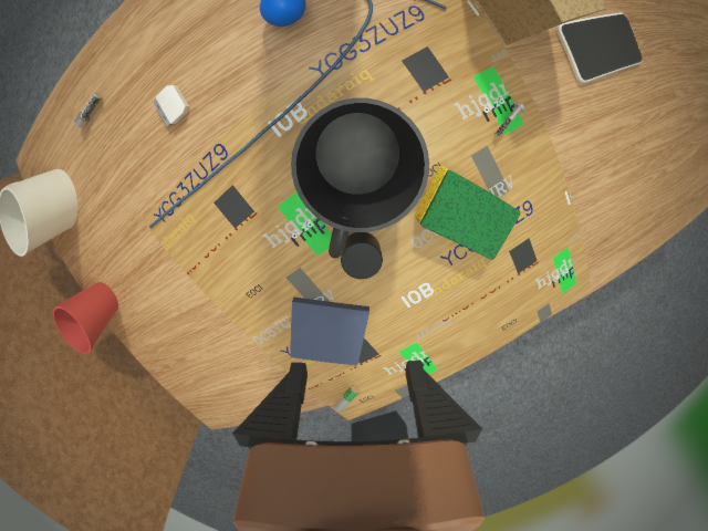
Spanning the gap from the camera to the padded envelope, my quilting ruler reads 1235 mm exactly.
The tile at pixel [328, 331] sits 331 mm from the camera.
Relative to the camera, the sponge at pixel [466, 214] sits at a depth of 249 mm.
